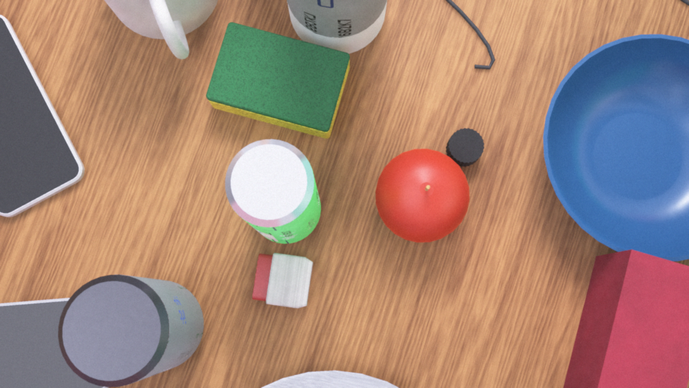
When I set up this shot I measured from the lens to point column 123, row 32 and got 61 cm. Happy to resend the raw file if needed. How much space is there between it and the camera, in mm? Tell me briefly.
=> Along the camera's viewing axis, point column 123, row 32 is 610 mm out.
